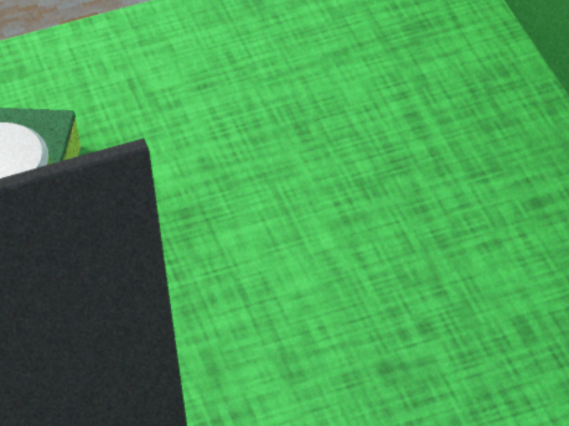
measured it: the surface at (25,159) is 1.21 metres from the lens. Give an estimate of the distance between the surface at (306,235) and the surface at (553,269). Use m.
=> around 0.15 metres
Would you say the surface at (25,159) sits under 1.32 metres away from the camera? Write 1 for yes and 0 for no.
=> 1
